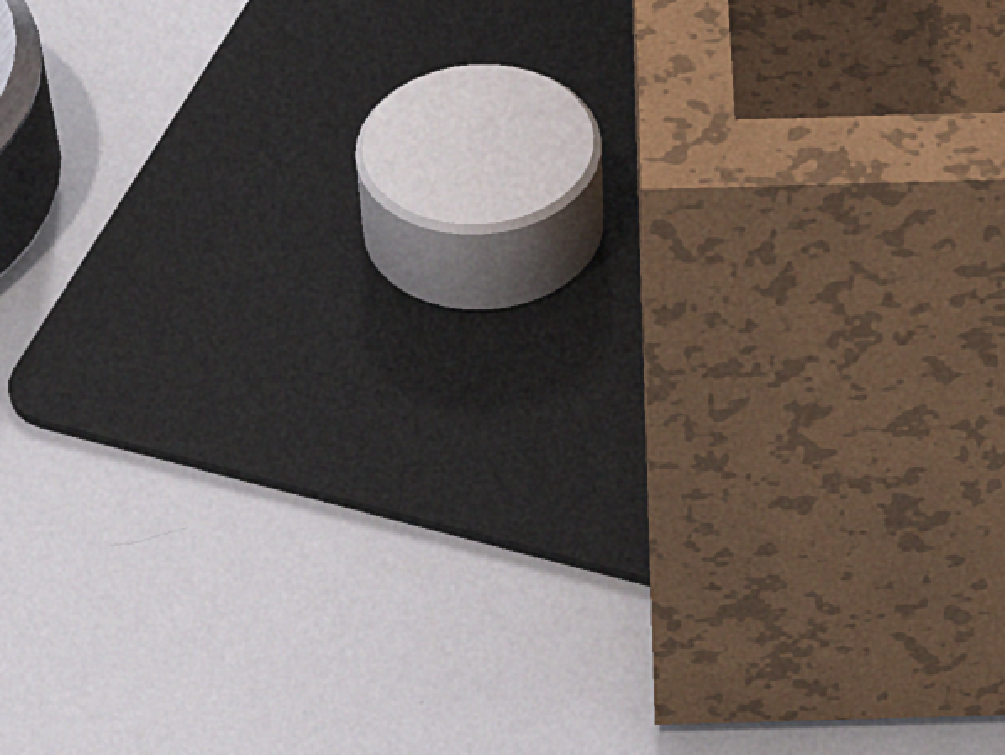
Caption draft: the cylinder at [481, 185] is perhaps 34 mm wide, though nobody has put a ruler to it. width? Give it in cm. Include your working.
Depth ≈ 63.1 cm
Edge pixels: (360, 186), (602, 186)
Size in the image = 602 − 360 = 242 px
Focal length ≈ 3560 px
Actual size = depth × size in the image / focal length = 63.1 × 242 / 3560 = 4.3 cm
